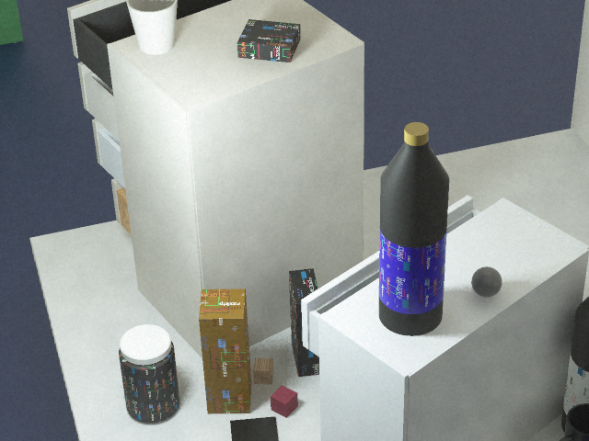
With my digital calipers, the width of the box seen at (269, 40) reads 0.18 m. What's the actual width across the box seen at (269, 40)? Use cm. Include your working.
True span = 18.0 cm (from the question)
Answer: 18.0 cm
